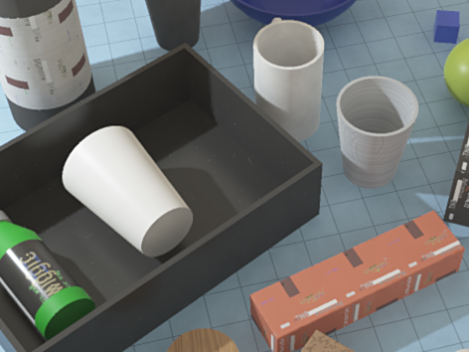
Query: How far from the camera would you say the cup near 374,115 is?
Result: 87.9 centimetres
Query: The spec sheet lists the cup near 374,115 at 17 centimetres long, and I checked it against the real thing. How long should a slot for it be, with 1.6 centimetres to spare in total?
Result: 18.6 centimetres
